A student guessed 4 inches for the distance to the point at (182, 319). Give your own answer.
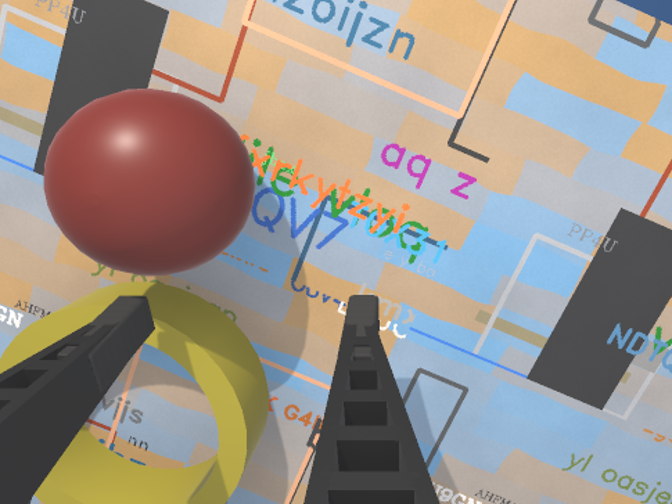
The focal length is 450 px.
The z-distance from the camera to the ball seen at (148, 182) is 5 inches.
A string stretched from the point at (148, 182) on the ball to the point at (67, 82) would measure 3 inches.
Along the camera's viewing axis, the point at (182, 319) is 7 inches out.
